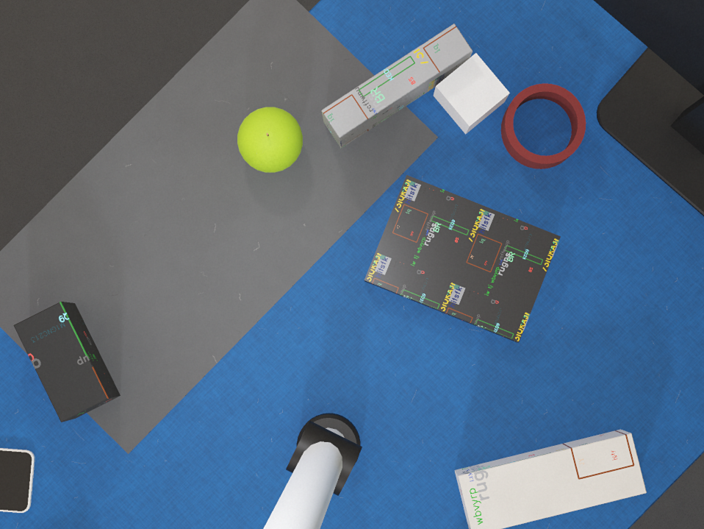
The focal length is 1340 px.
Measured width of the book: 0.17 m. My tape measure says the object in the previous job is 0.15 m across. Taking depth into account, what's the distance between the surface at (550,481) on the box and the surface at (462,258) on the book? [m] 0.35m
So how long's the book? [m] 0.25m
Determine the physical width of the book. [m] 0.17m
